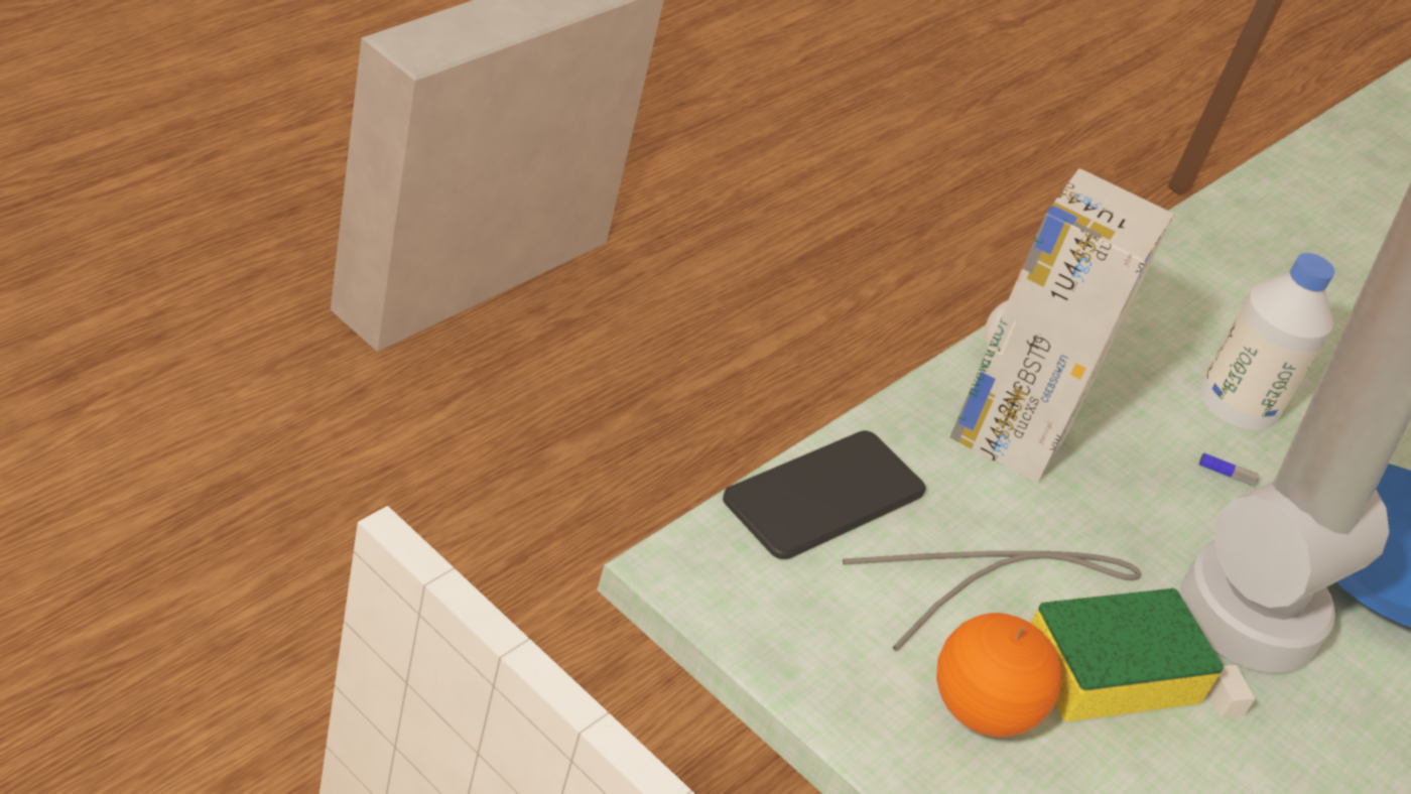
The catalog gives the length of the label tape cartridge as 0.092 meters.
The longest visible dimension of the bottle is 0.15 meters.
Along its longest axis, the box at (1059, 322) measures 0.22 meters.
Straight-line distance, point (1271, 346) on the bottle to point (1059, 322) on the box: 0.23 meters.
